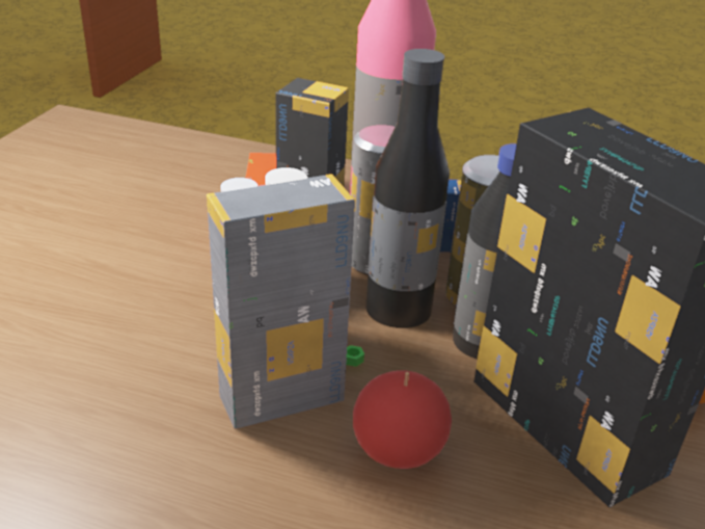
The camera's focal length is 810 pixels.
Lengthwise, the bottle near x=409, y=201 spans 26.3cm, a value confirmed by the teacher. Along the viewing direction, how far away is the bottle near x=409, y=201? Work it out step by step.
Physical size ≈ 26.3 cm, as given
Edges: (400, 328), (421, 49)
Apparent size = √((421 - 400)² + (328 - 49)²) = 280 px
Distance = focal length × physical size / apparent size = 810 × 26.3 / 280 = 76.1 cm
